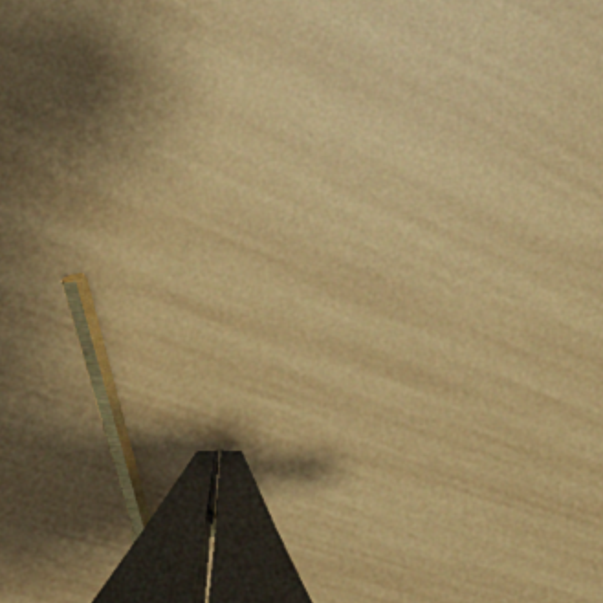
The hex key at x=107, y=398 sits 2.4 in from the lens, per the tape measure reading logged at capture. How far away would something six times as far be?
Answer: That comes to 14.4 in.
